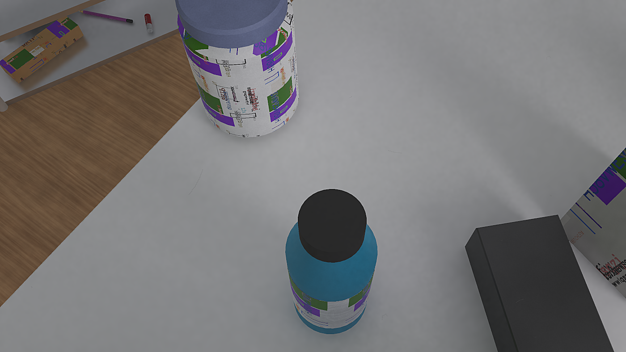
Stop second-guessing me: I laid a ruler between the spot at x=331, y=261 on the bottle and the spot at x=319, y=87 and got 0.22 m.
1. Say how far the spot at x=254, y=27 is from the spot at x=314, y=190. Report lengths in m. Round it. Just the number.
0.13
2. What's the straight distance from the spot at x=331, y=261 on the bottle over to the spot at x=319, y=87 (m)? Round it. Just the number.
0.22
